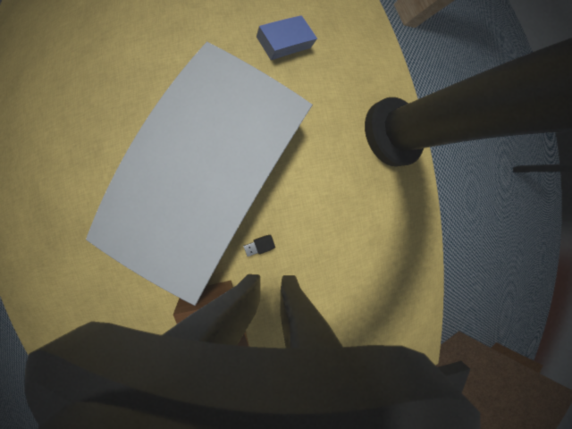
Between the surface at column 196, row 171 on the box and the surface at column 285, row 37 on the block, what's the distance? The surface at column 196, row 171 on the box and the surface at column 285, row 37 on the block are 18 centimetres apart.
18 centimetres.
